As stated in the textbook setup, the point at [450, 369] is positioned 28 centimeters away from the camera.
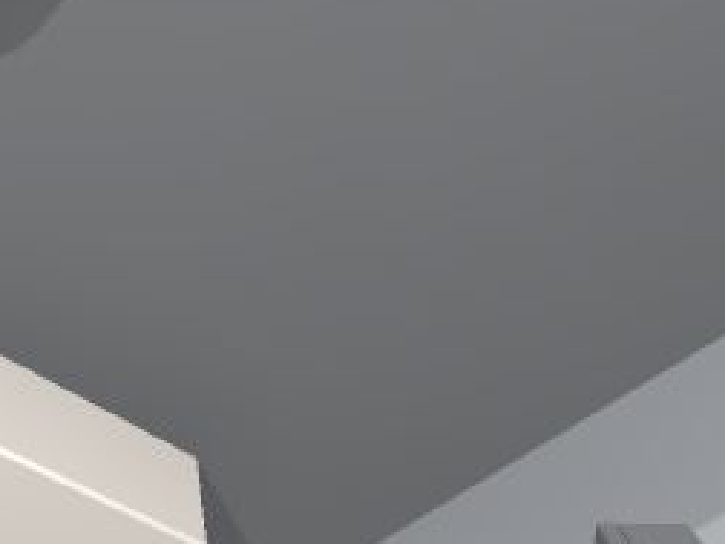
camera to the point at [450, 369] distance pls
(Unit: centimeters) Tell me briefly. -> Along the camera's viewing axis, the point at [450, 369] is 28 centimeters out.
